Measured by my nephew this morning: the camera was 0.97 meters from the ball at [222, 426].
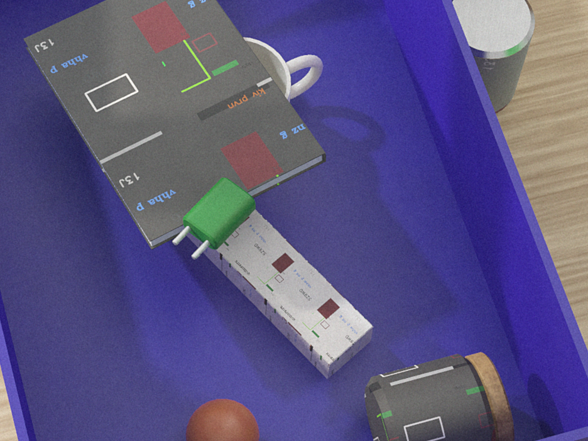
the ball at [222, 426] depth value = 0.97 meters.
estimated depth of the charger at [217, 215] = 0.96 meters.
